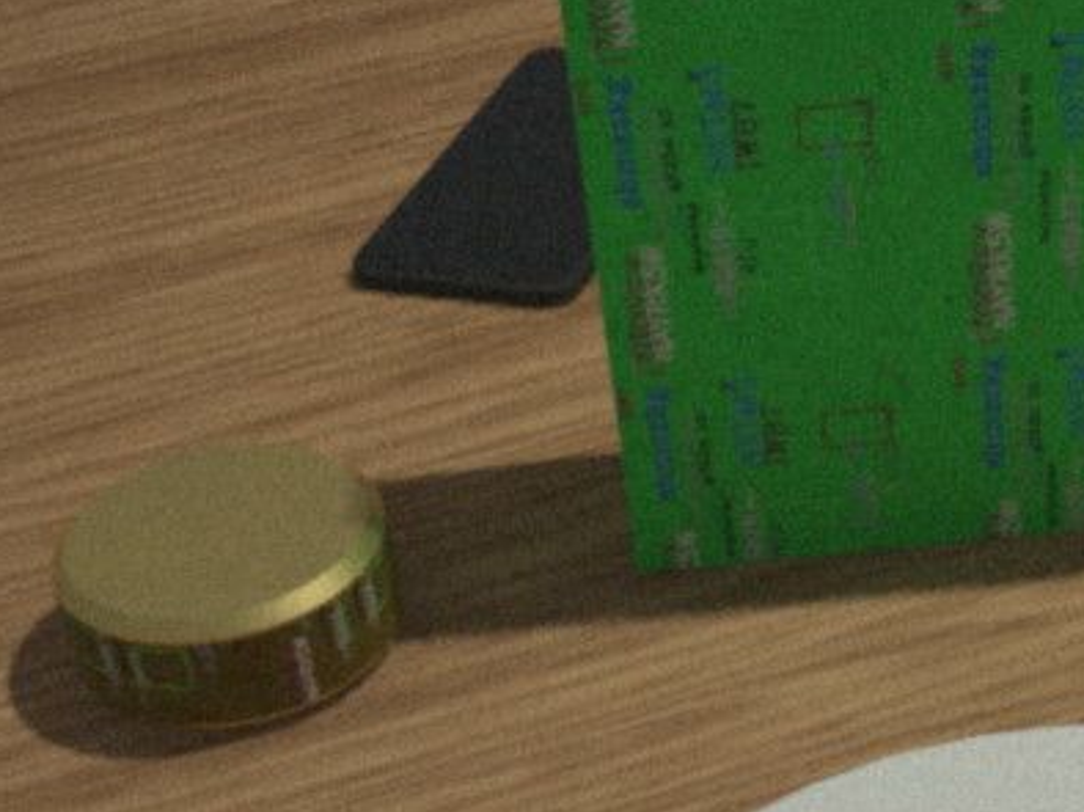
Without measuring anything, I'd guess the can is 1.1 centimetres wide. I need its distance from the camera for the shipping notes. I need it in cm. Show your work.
Real size ≈ 8.1 cm
Endpoints: (64, 619), (390, 554)
Apparent size = √((390 - 64)² + (619 - 554)²) = 332 px
Focal length ≈ 2840 px
Depth = focal length · real size / apparent size = 2840 · 8.1 / 332 = 69.3 cm
